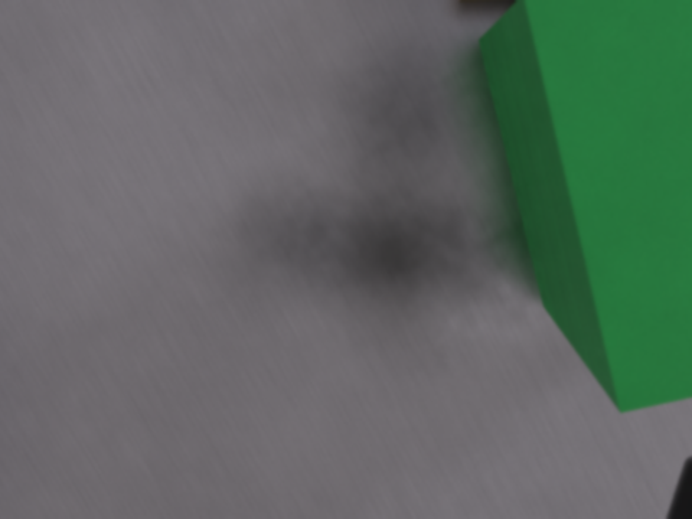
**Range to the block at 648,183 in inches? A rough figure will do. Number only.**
6

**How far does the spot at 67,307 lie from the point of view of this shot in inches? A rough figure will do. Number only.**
10

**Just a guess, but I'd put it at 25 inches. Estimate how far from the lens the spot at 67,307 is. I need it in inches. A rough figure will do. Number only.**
10

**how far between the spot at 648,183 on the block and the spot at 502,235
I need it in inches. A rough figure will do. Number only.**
4

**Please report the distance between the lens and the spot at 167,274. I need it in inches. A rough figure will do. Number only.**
10

